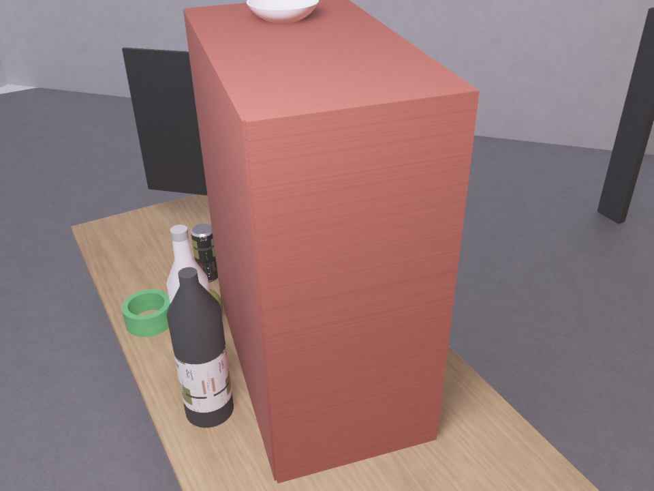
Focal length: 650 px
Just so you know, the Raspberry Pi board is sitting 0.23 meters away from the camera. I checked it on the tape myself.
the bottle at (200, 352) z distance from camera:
1.06 meters
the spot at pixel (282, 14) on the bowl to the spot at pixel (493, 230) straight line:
2.48 meters
